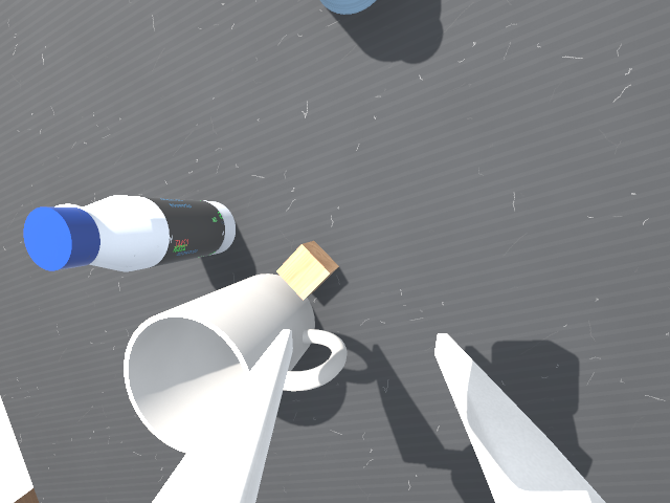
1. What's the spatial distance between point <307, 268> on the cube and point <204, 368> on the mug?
Just about 106 millimeters.
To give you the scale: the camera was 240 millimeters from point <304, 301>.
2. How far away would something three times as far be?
It works out to 720 millimeters.
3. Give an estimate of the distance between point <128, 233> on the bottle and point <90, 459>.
342 millimeters
